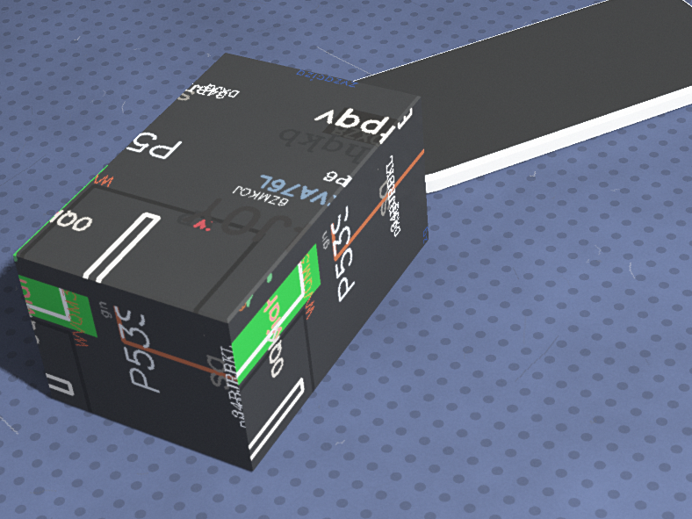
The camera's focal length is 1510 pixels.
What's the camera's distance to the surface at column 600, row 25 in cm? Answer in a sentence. Measured from the camera, the surface at column 600, row 25 is 61.4 cm away.
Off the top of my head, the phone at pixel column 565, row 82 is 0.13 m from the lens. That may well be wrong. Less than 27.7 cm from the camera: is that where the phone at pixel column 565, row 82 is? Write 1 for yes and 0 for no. 0
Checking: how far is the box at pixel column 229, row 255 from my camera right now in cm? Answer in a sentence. The distance between the lens and the box at pixel column 229, row 255 is 43.3 cm.
